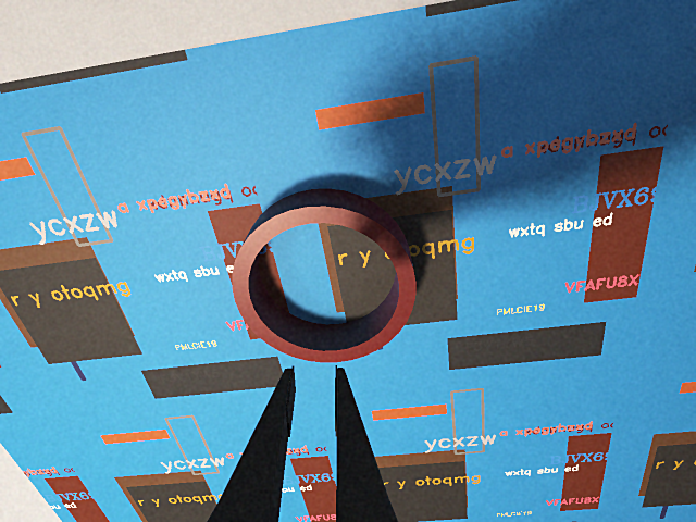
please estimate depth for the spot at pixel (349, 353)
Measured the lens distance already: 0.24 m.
0.24 m
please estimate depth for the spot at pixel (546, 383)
approximately 0.278 m
